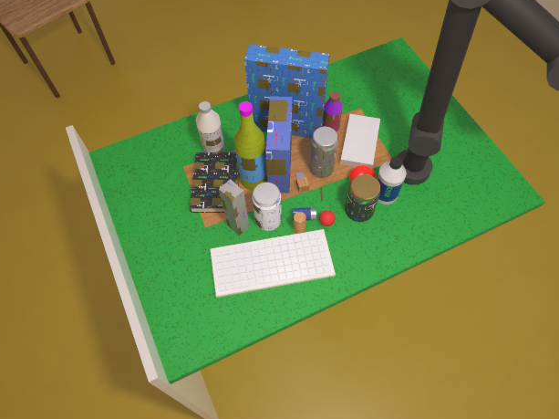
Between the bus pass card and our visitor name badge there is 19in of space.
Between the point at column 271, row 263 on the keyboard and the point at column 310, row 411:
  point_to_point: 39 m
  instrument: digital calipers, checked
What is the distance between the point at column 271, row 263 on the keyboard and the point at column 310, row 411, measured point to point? That 39 m doesn't fit this picture. I'd estimate 38.7in.
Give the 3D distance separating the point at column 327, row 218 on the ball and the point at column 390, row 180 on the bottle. 7.3in
